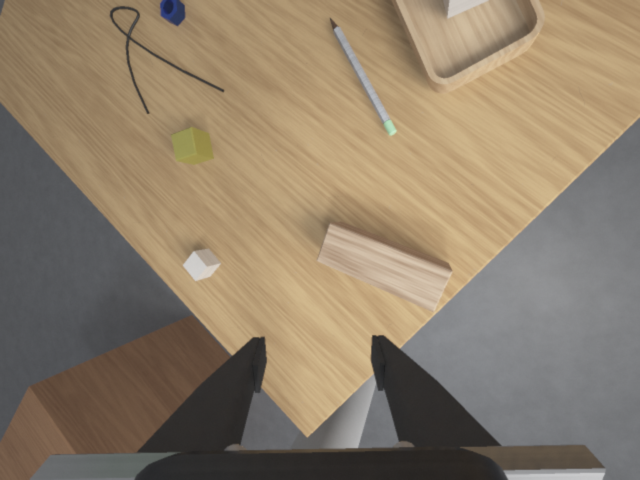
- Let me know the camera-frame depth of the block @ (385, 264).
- 25.8 centimeters
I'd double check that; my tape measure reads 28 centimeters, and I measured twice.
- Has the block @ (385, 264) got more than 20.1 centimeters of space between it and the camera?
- Yes
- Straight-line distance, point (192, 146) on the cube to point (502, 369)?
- 116.9 centimeters
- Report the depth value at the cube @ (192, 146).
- 36.2 centimeters
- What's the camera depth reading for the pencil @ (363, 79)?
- 31.2 centimeters
